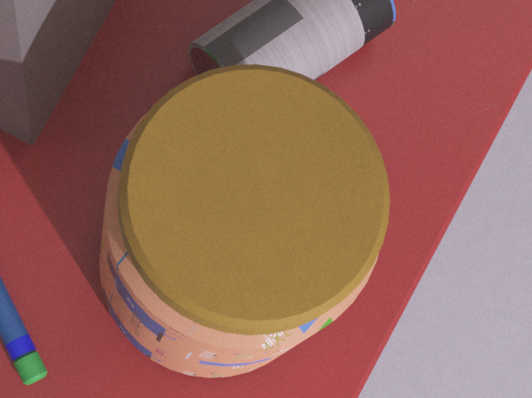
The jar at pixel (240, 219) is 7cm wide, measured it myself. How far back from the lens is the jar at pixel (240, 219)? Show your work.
Real size = 7.0 cm (given)
Edge pixels: (161, 98), (311, 335)
Size in pixels = sqrt((311 - 161)**2 + (335 - 98)**2) = 280 px
Focal length ~ 1270 px
Depth = focal length * real size / size in pixels = 1270 * 7.0 / 280 = 31.8 cm
